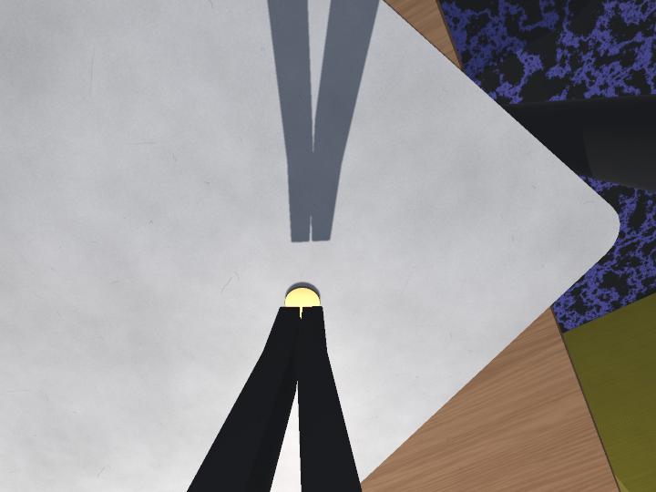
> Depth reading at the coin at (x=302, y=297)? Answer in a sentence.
It's roughly 17.2 centimeters from the lens.
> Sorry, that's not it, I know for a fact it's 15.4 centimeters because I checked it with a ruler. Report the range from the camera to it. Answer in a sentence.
No need to estimate: it's 15.4 centimeters.
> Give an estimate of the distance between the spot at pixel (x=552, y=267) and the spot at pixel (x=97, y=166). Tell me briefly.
Straight line: 20.1 centimeters.
